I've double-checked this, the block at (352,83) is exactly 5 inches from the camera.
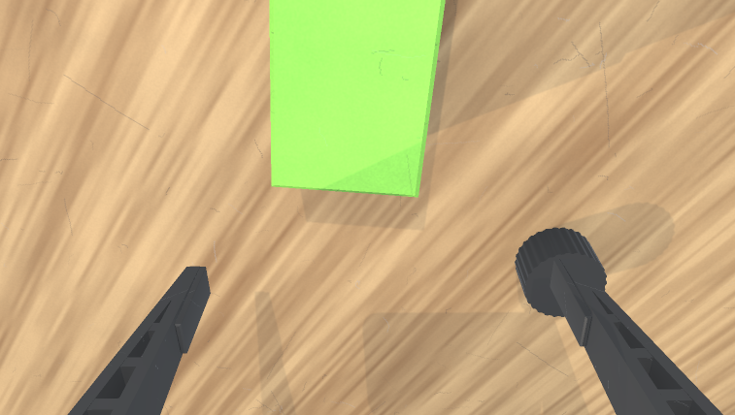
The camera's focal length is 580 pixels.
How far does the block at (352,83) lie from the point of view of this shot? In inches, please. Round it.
5 inches

